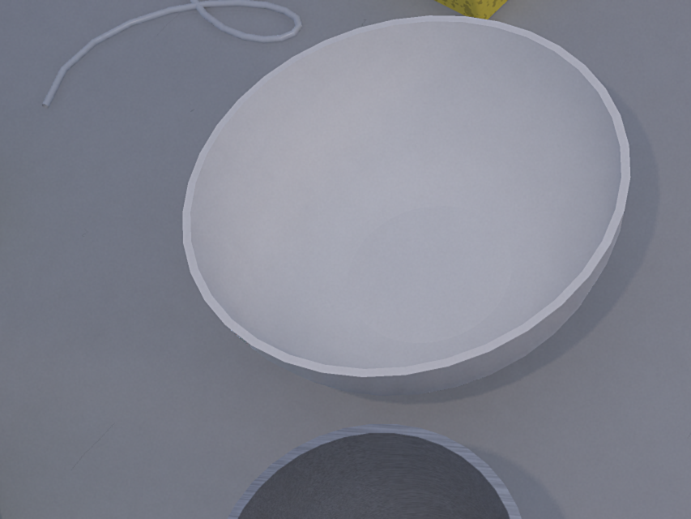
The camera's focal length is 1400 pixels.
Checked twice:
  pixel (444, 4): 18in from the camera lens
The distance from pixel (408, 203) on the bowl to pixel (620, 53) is 3.3in.
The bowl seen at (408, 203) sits 16.2in from the camera.
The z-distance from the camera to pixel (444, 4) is 18in.
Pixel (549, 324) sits 13.1in from the camera.
